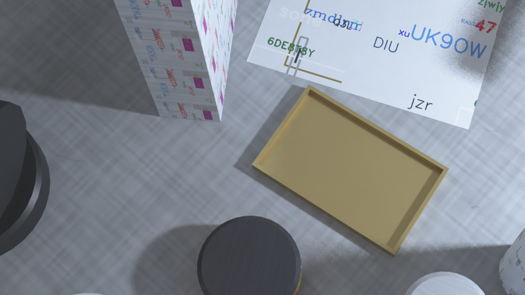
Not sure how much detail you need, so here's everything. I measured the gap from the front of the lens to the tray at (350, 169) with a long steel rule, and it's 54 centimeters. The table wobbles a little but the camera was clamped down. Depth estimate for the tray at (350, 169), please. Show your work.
Depth = 54.0 cm (given)
Answer: 54.0 cm
